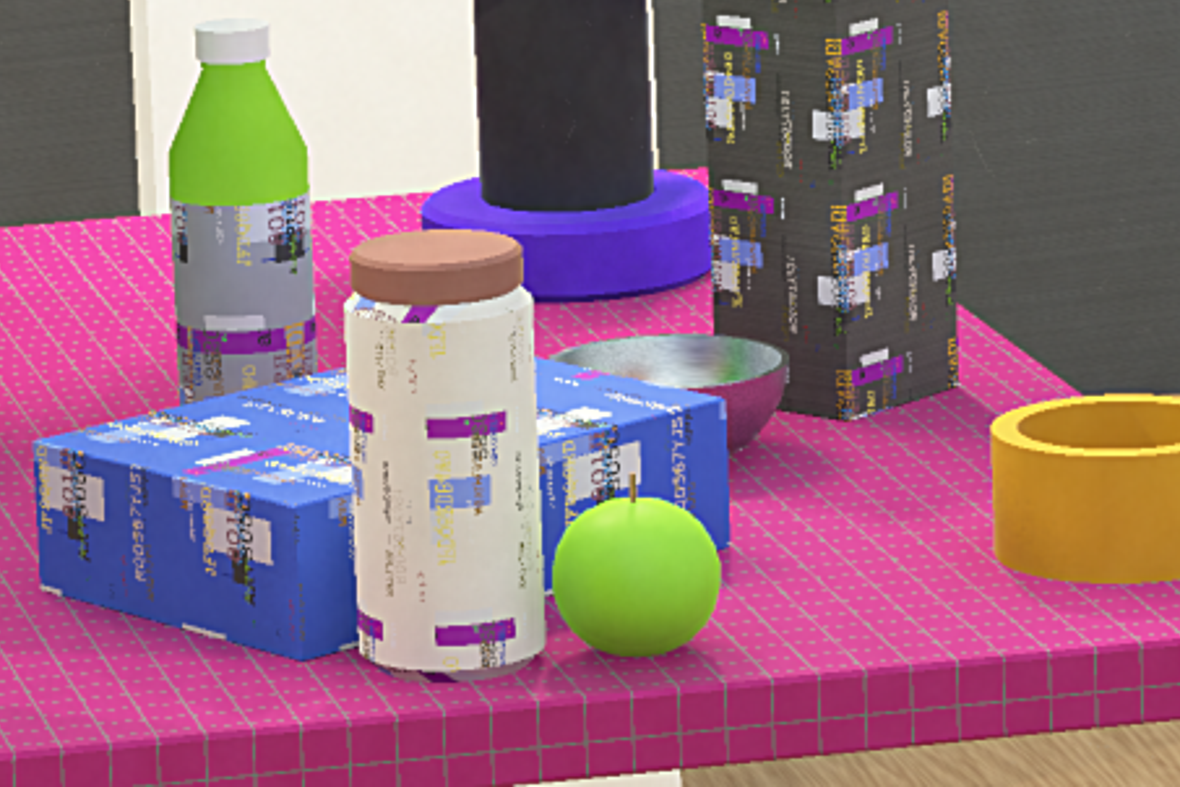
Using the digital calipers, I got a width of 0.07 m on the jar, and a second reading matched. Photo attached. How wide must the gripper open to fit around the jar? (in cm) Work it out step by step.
Real size = 7.0 cm (your figure)
There's nothing to calculate: the width is 7.0 cm.
